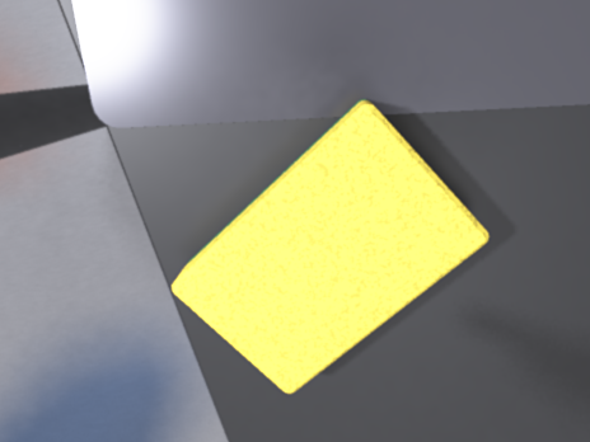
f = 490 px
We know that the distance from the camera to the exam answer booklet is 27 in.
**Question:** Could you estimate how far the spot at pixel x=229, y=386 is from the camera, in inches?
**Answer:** 9.8

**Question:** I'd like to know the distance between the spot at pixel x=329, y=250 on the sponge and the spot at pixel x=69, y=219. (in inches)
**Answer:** 48.3

